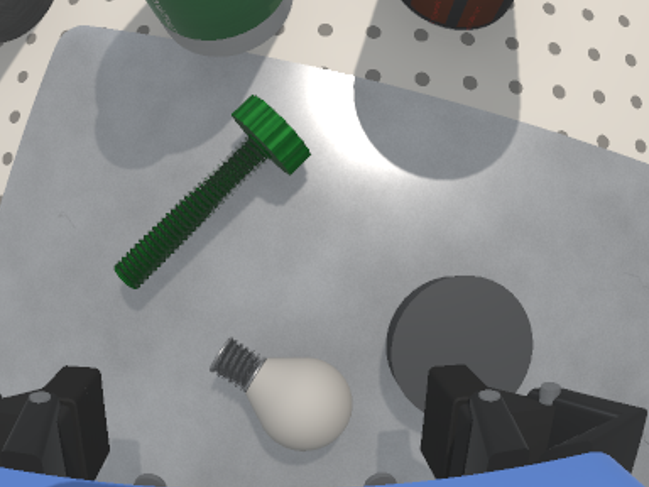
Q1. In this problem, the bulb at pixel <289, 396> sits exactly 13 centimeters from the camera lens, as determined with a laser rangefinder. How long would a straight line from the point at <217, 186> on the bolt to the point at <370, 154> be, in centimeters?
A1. ~4.9 centimeters

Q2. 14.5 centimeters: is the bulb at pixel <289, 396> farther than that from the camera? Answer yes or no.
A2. no

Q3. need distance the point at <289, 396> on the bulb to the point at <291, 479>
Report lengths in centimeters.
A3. ~4.2 centimeters

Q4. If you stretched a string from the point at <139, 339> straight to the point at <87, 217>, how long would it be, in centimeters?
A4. ~4.4 centimeters

